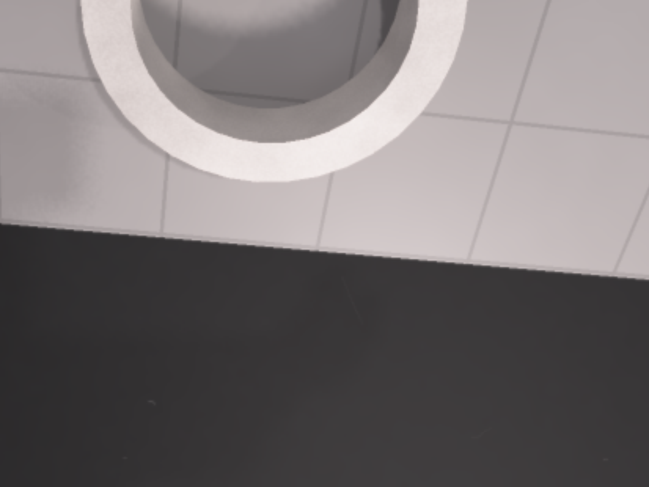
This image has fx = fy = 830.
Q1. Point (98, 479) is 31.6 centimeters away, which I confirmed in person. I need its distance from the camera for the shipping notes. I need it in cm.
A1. 31.6 centimeters.

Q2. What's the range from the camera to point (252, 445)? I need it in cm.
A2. 31.3 centimeters.

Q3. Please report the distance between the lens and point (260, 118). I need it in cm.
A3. 23.1 centimeters.

